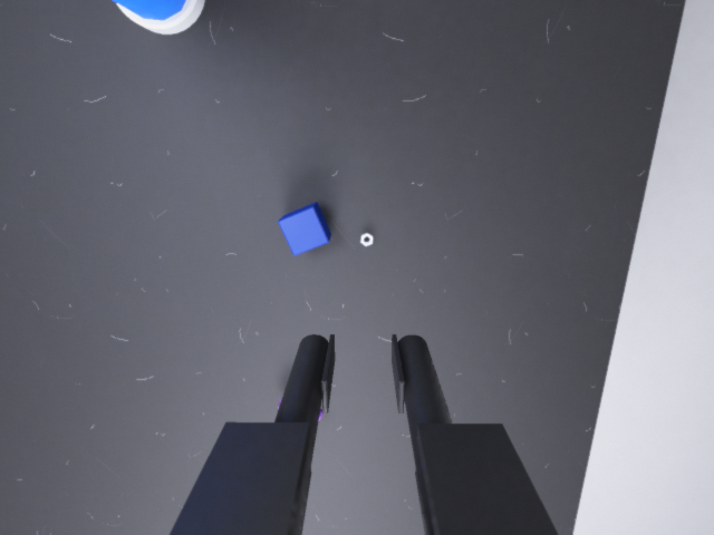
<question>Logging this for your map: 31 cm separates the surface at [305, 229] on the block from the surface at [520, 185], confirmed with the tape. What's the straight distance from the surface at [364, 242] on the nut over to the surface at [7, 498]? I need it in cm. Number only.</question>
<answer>82.8</answer>
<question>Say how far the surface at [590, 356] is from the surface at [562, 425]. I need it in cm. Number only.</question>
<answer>13.6</answer>
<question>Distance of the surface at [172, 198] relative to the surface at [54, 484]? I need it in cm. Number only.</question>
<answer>59.7</answer>
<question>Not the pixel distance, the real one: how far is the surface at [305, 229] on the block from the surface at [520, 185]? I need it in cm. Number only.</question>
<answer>31</answer>
